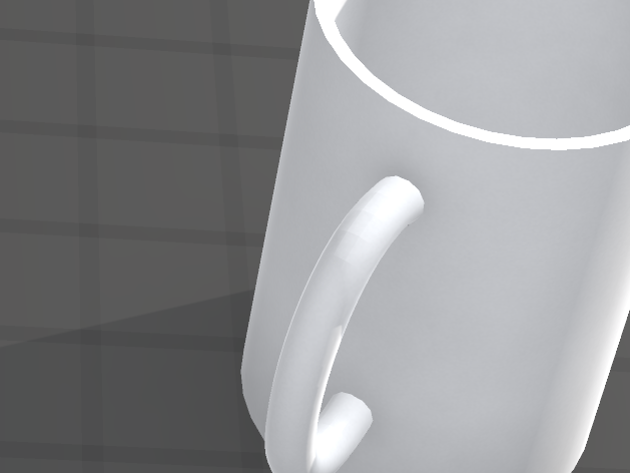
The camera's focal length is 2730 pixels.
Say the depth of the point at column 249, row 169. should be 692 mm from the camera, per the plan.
Approximately 646 mm.

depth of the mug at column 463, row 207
Looks like 513 mm.

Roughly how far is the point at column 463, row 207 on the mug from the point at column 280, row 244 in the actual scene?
It's about 56 mm.

